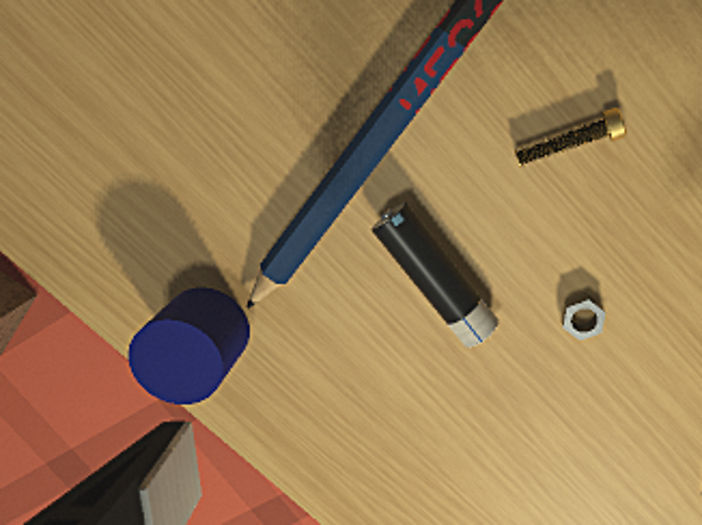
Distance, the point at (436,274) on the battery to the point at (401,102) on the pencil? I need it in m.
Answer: ~0.053 m
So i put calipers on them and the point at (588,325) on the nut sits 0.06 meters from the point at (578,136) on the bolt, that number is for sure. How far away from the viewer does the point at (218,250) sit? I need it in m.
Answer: ~0.222 m
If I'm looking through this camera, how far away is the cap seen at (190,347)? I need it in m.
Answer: ~0.206 m
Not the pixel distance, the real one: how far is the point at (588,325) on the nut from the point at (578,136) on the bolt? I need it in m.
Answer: 0.06 m
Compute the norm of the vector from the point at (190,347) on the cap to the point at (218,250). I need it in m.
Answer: ~0.033 m
